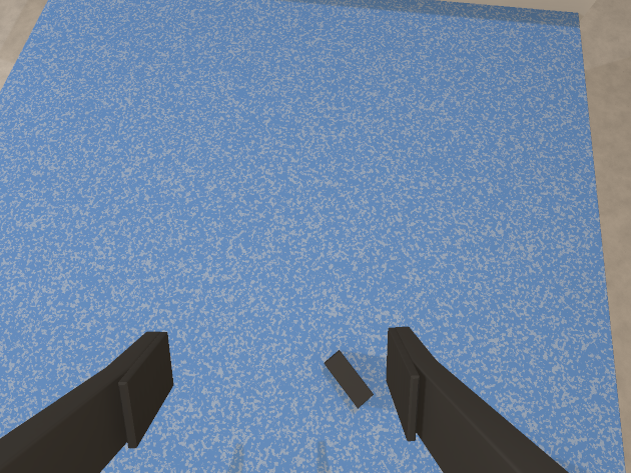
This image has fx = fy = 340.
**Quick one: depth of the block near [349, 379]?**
35.7 centimeters

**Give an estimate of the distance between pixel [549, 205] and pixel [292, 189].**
33.7 centimeters

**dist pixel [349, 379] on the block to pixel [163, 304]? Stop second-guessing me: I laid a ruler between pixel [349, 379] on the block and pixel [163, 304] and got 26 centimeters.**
26 centimeters

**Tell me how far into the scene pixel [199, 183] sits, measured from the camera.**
51 centimeters

